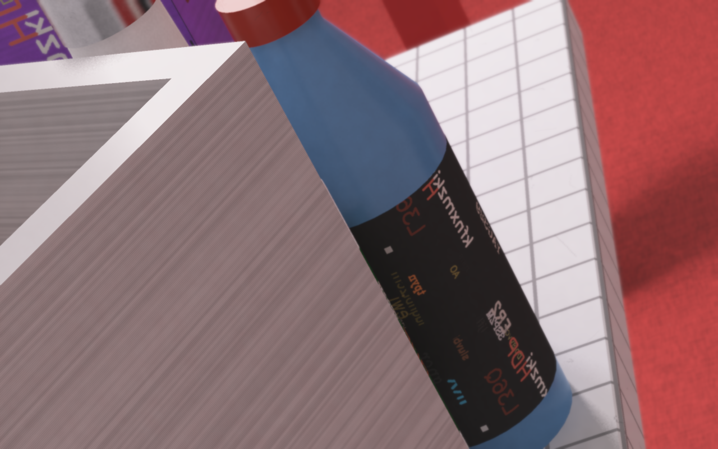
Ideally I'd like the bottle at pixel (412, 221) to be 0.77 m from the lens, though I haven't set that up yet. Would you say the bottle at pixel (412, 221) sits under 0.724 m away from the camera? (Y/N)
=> Y
